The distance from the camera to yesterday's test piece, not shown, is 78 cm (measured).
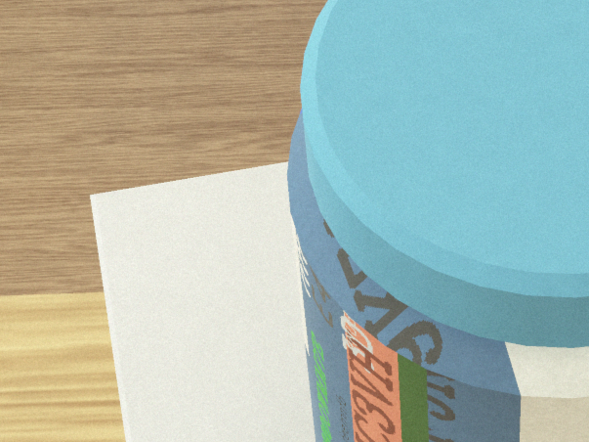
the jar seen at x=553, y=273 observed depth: 27.5 cm
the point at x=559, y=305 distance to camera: 27.7 cm
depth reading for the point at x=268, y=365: 40.4 cm
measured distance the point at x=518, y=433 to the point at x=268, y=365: 11.3 cm
